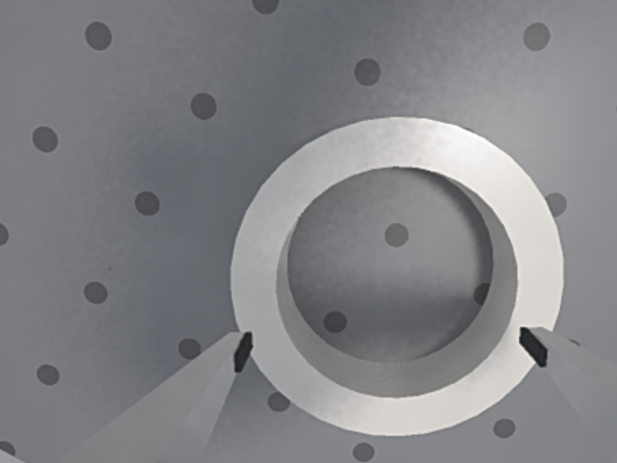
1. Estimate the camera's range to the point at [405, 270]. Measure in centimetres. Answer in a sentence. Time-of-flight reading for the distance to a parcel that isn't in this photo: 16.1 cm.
It's roughly 15.7 cm from the lens.
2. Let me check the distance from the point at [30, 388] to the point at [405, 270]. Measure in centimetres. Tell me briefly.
Somewhere around 15.3 cm.
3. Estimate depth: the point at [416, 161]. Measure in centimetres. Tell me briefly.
12.6 cm or so.
